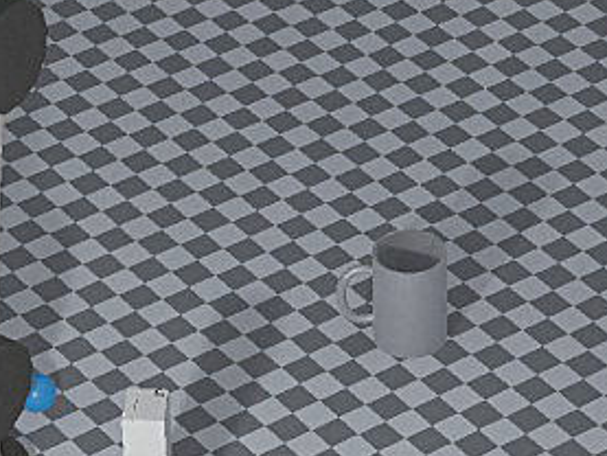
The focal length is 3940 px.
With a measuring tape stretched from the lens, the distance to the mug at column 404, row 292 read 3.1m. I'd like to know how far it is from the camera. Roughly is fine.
3.1m

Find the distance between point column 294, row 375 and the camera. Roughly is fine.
3.1m

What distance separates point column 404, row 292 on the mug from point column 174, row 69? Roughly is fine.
0.5m

